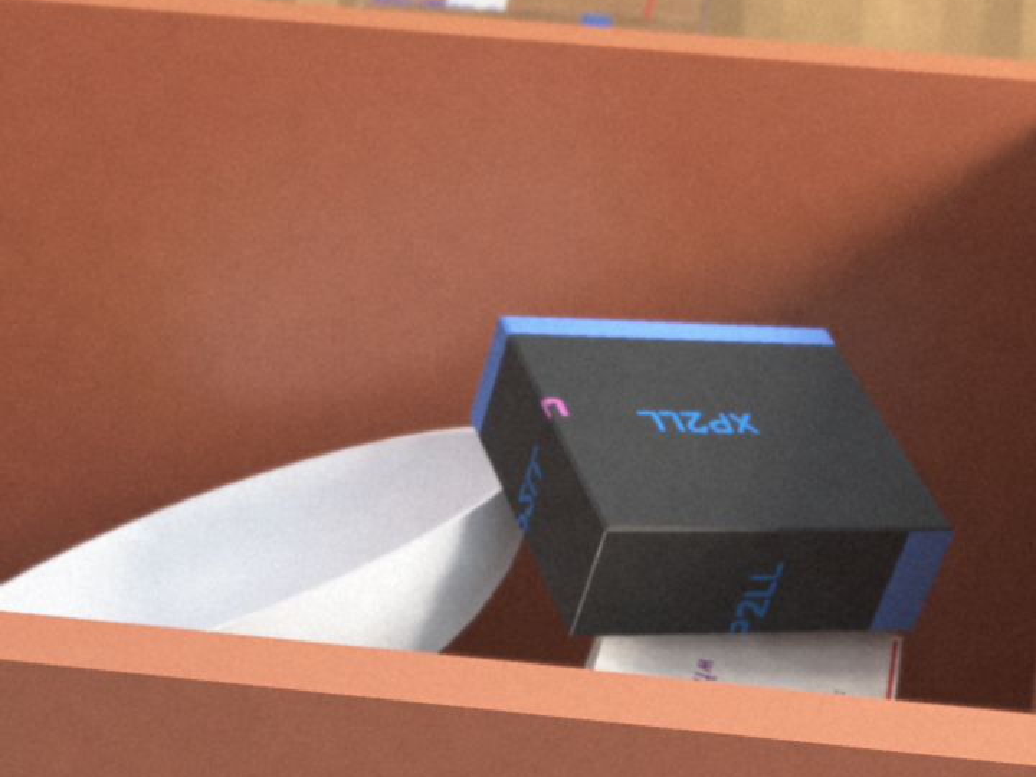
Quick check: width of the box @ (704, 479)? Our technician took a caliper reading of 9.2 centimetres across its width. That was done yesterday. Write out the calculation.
True span = 9.2 cm (from the question)
So the width is 9.2 cm.
